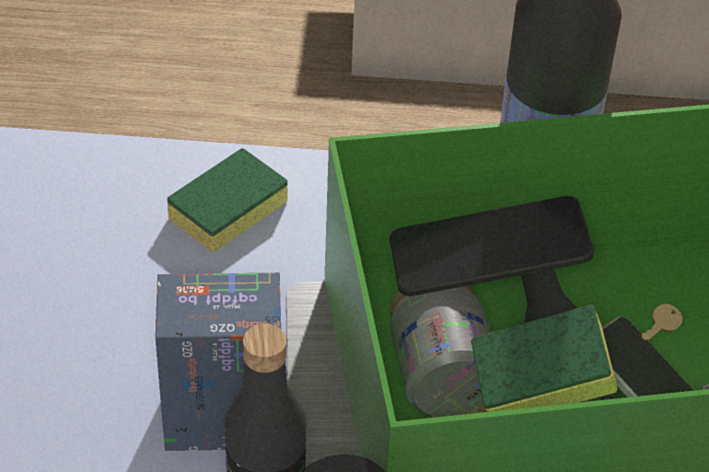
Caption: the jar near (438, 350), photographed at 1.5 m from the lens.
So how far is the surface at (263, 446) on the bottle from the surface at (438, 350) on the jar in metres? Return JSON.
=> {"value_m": 0.2}
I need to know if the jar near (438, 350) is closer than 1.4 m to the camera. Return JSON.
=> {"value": false}
